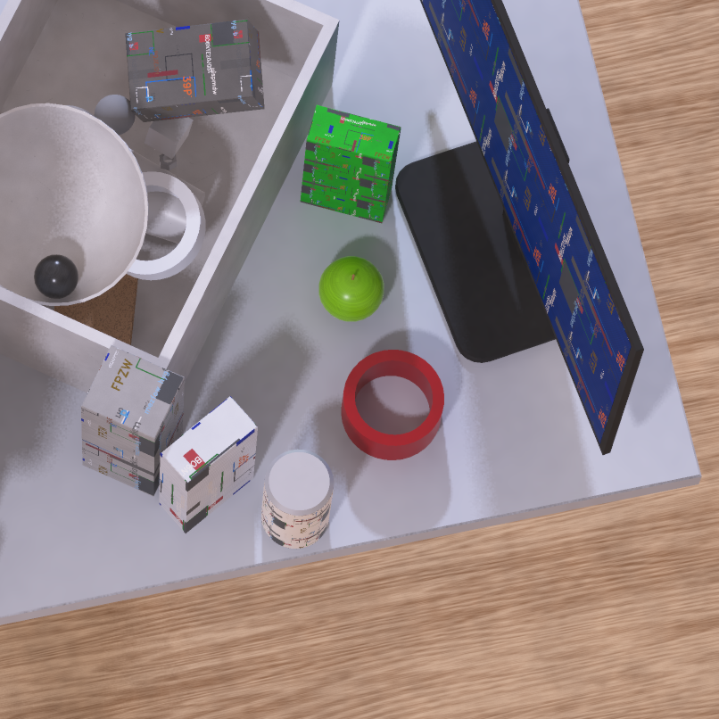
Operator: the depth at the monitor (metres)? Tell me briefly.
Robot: Looks like 4.61 meters.
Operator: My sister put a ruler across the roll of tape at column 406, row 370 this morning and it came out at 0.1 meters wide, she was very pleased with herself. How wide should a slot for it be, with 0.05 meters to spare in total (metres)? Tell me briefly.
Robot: It works out to 0.15 meters.
